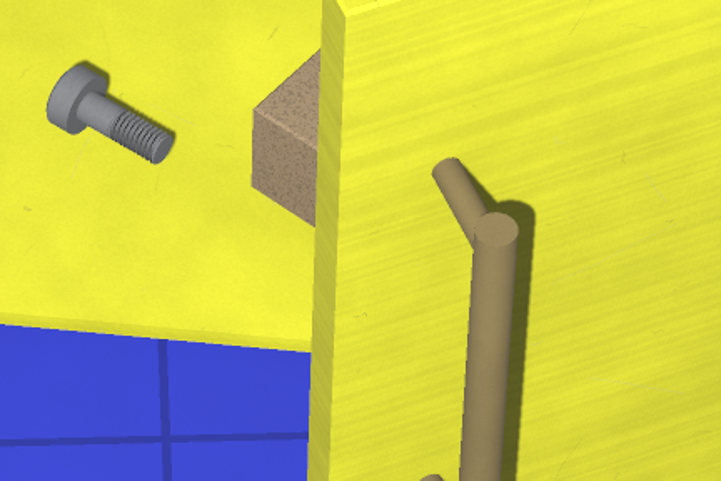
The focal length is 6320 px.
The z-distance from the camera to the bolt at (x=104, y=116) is 1.82 metres.
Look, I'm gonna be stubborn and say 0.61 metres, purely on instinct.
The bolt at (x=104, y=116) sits 1.82 metres from the camera.
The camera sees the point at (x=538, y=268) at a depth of 1.62 metres.
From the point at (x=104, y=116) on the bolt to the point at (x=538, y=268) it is 0.24 metres.
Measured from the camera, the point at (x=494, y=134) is 1.57 metres away.
